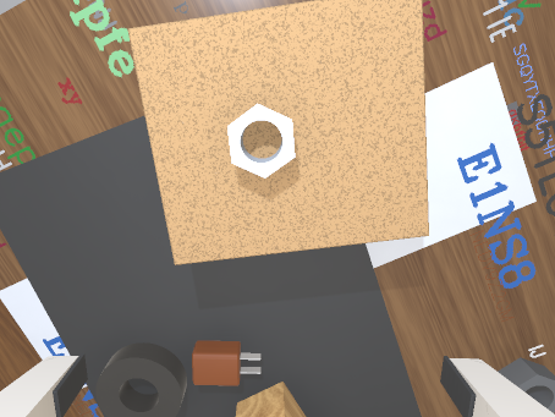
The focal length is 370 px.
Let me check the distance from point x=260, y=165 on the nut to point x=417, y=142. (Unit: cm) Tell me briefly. Roughly 8.6 centimetres.
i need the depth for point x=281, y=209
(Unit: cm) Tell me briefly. About 20.9 centimetres.
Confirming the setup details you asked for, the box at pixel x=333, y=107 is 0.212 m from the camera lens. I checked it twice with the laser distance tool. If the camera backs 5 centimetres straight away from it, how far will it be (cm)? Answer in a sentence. It works out to 26.2 centimetres.
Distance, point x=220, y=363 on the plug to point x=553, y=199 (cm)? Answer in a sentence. I get 30 centimetres.
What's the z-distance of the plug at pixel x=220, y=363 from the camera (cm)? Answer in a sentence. The camera is 31.1 centimetres from the plug at pixel x=220, y=363.
